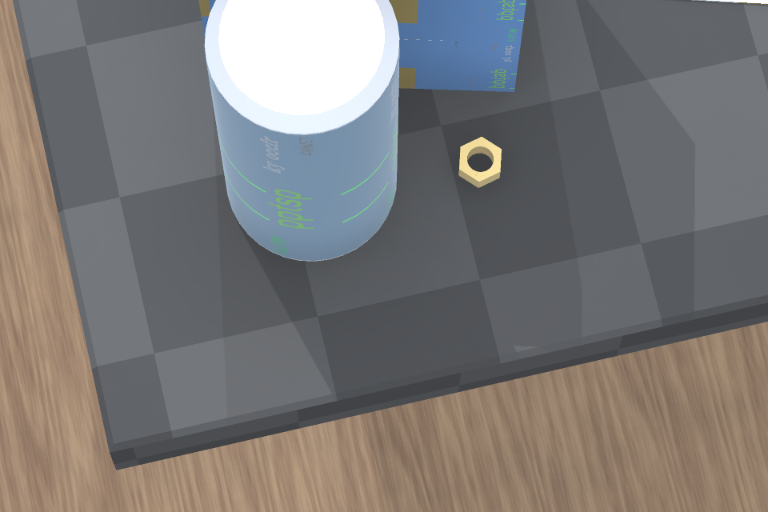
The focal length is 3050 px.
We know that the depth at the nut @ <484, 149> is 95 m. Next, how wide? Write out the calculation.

95 m can't be right, so I'll go by the picture.
Depth: about 95.0 cm
Edges: (459, 161), (500, 163)
Size in pixels = sqrt((500 - 459)^2 + (163 - 161)^2) = 41 px
True size = depth * size in pixels / focal length = 95.0 * 41 / 3050 = 1.3 cm
